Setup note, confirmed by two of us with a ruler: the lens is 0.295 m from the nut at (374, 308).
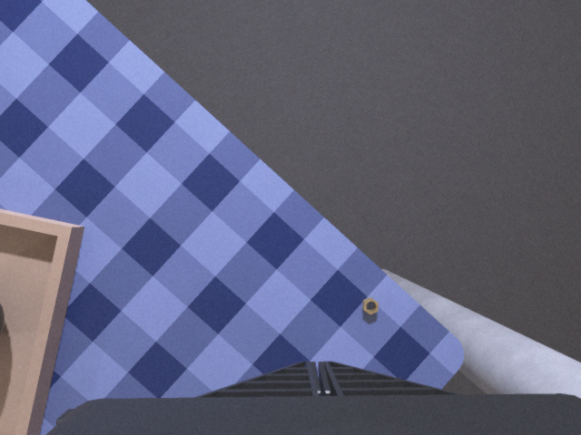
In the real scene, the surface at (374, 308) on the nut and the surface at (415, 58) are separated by 1.168 m, point to point.
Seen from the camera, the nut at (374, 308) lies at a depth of 0.295 m.
